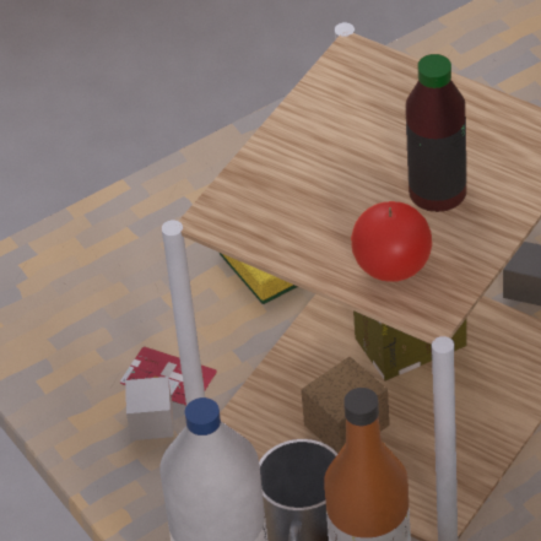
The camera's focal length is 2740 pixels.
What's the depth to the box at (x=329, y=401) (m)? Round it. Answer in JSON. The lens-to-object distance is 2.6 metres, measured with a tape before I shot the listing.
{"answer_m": 2.6}
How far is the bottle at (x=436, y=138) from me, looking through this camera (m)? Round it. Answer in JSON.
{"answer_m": 2.4}
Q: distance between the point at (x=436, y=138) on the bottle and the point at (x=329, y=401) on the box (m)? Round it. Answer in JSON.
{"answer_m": 0.4}
